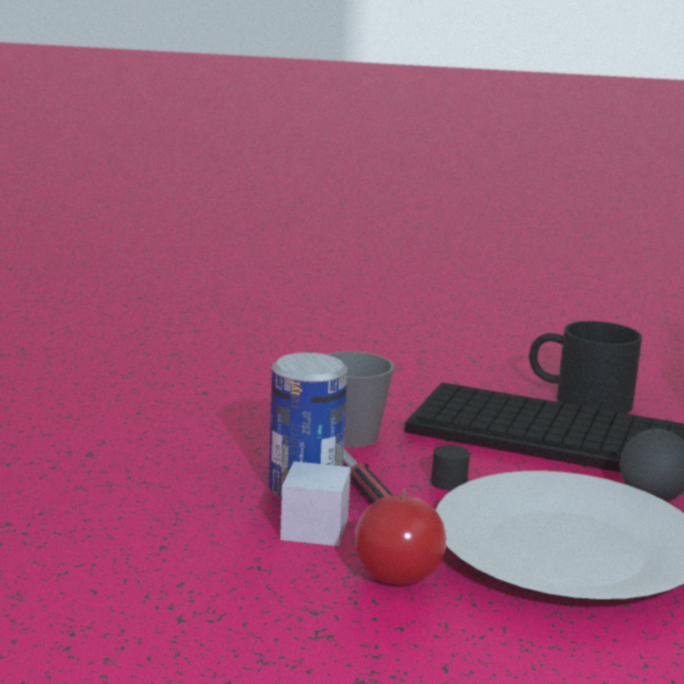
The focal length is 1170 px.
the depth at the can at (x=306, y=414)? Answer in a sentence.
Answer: Relative to the camera, the can at (x=306, y=414) sits at a depth of 1.001 m.
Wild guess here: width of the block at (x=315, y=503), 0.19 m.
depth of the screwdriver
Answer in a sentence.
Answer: Relative to the camera, the screwdriver sits at a depth of 1.049 m.
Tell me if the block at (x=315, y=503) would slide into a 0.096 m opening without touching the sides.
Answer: Yes.
